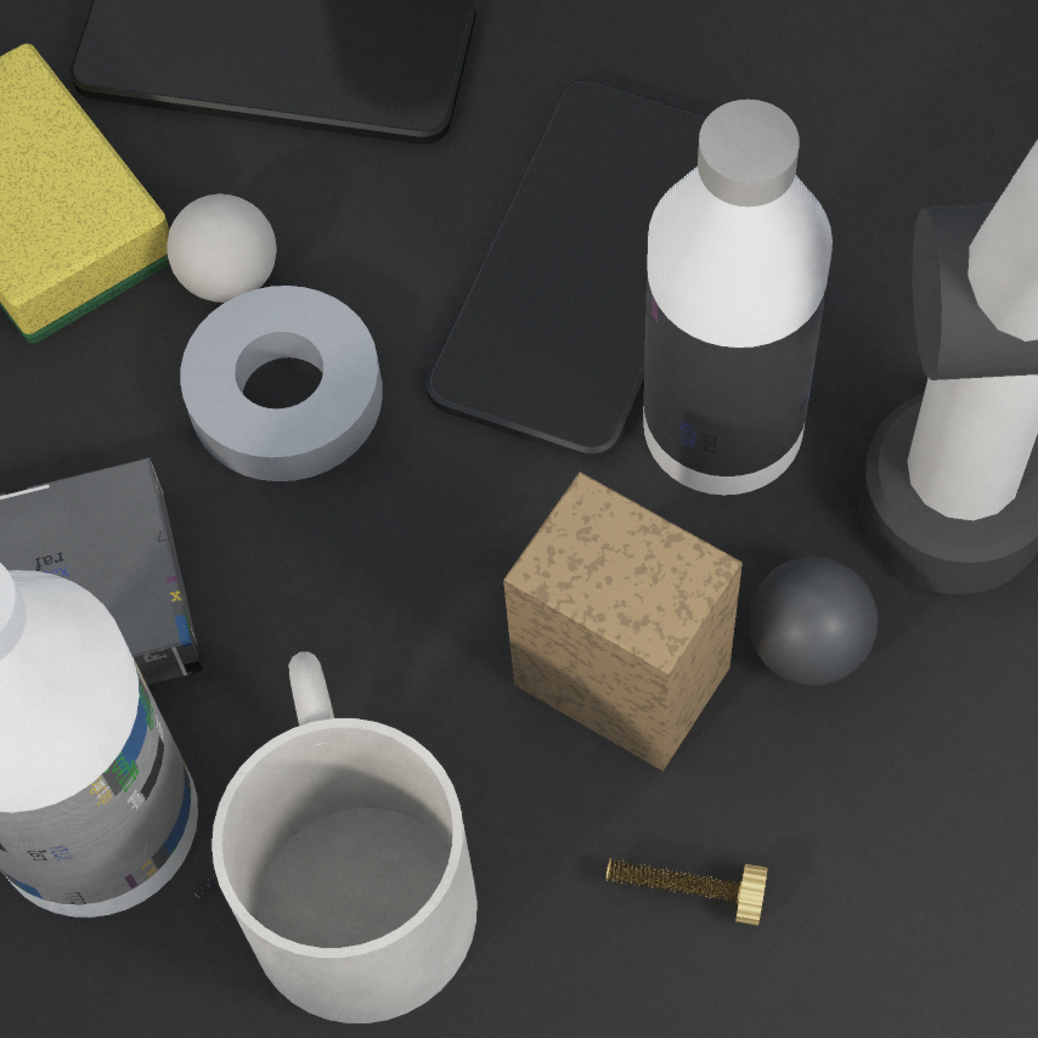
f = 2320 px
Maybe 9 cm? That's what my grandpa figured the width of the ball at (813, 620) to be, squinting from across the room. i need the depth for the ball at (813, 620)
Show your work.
True span ≈ 4.3 cm
Edge pixels: (749, 621), (876, 621)
Apparent span = 876 - 749 = 127 px
Depth = focal length · true span / apparent span = 2320 · 4.3 / 127 = 78.6 cm
